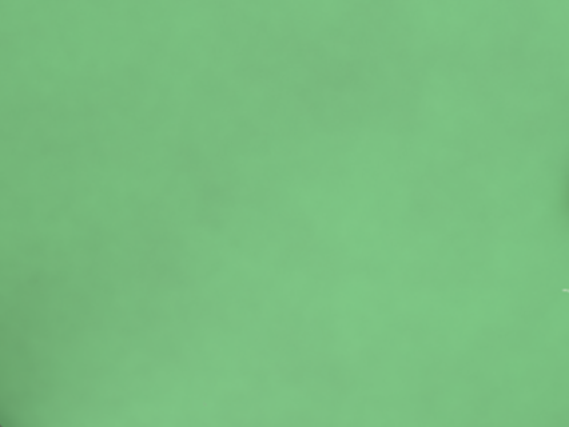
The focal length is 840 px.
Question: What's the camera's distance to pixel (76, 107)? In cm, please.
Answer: 41 cm

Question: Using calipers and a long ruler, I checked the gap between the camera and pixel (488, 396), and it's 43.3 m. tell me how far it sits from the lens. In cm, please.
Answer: I think there's been a mix-up: it looks like 43.3 cm, not 43.3 m.

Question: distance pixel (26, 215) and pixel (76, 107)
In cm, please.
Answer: 6.2 cm

